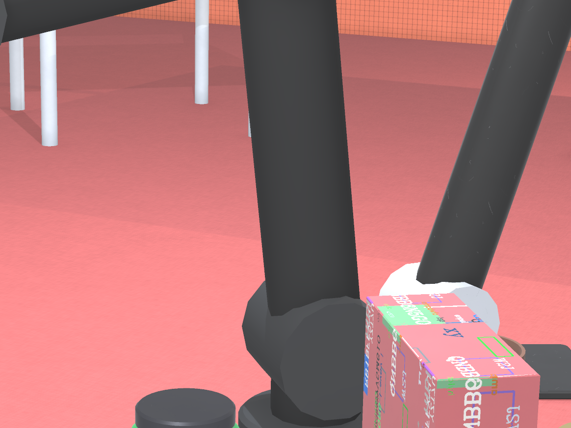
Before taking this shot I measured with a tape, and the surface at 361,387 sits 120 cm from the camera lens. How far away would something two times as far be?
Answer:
That comes to 240 cm.
